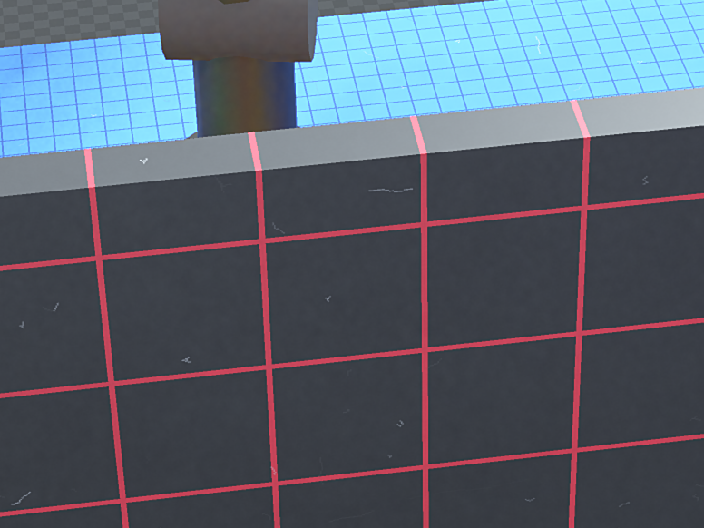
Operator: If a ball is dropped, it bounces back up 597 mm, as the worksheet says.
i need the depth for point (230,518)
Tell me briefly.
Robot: I'd estimate 876 mm.
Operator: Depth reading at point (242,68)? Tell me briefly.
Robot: The depth is 1576 mm.
